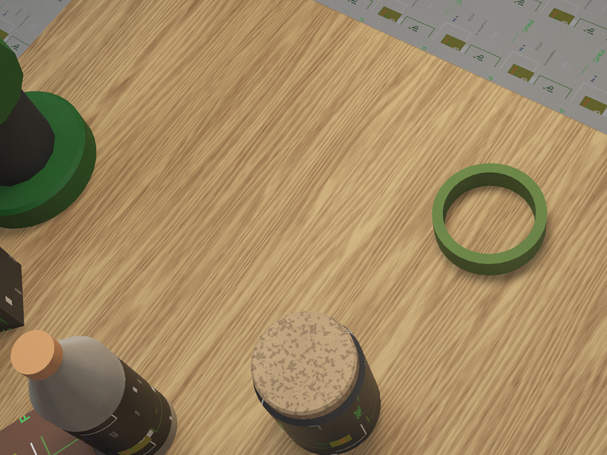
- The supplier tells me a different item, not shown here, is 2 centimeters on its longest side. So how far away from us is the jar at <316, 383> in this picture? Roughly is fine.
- 63 centimeters
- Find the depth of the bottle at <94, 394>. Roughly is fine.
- 63 centimeters
